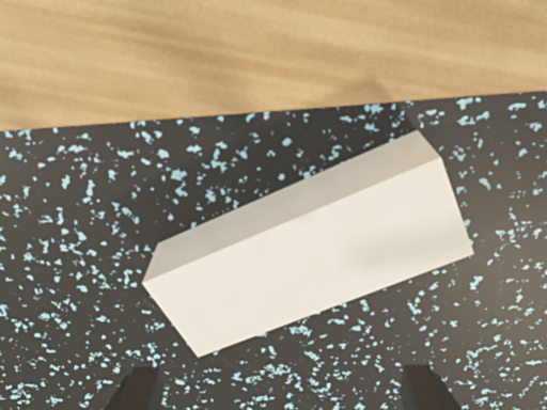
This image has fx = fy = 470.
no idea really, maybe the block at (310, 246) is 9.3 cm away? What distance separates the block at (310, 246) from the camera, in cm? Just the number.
12.2
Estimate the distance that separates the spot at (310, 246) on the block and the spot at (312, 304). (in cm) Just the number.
1.9
